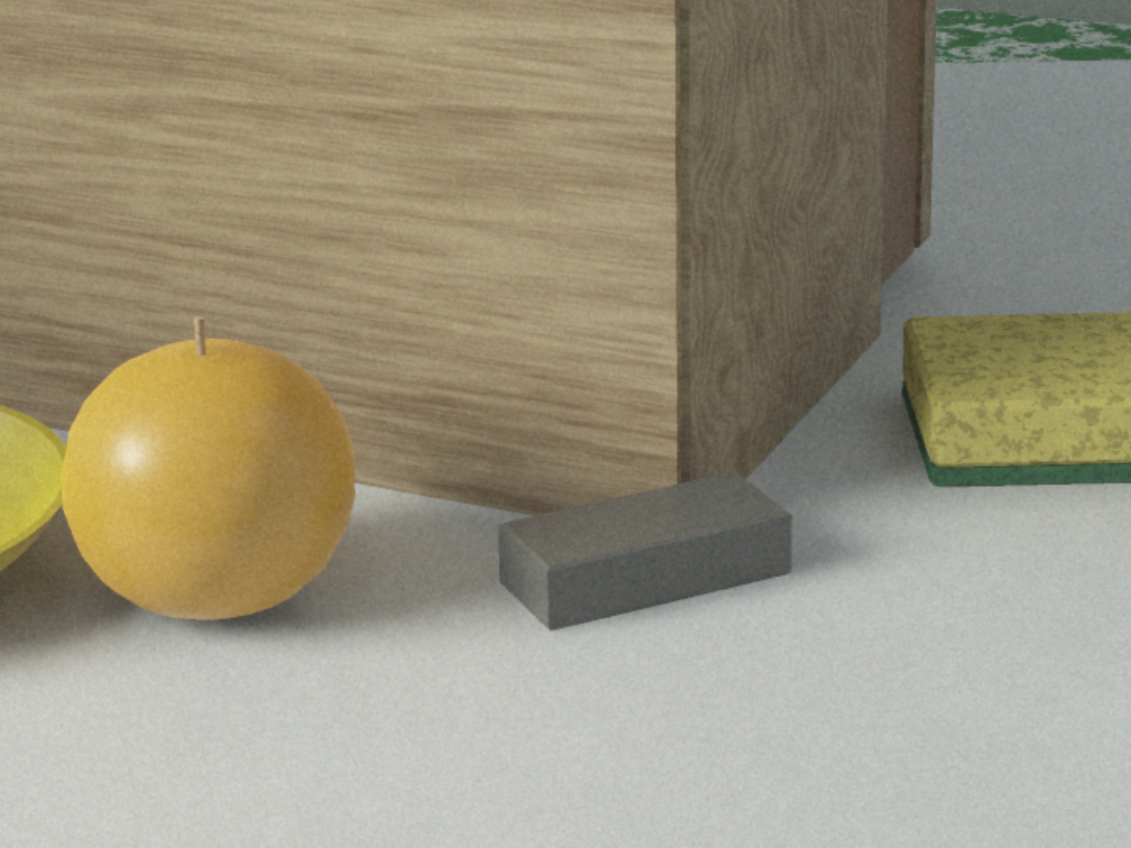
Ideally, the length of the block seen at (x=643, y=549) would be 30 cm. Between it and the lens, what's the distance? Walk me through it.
Actual size ~ 8.1 cm
Edges: (500, 582), (790, 518)
Size in the image = sqrt((790 - 500)**2 + (582 - 518)**2) = 297 px
Focal length ~ 2900 px
Distance = focal length * actual size / size in the image = 2900 * 8.1 / 297 = 79.1 cm
